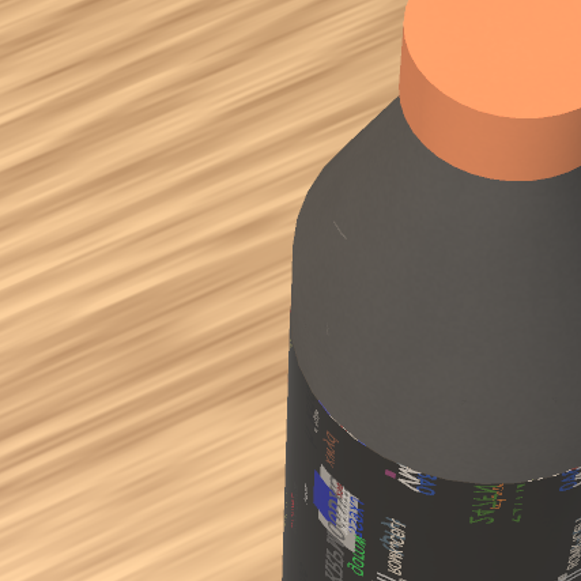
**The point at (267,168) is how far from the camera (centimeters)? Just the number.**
57.9

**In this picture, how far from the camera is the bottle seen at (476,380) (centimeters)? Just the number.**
40.8

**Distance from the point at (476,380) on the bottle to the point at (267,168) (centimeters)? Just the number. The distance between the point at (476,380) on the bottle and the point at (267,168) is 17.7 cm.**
17.7

